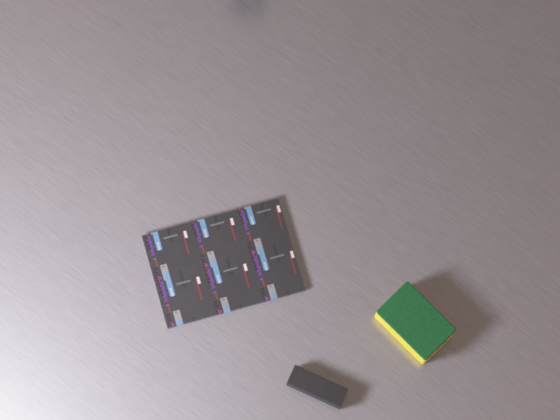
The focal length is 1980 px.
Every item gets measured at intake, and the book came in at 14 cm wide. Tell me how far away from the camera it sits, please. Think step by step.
Real size = 14.0 cm (your figure)
Endpoints: (210, 217), (236, 309)
Size in pixels = √((236 − 210)² + (309 − 217)²) = 96 px
Depth = focal length × real size / size in pixels = 1980 × 14.0 / 96 = 288.8 cm
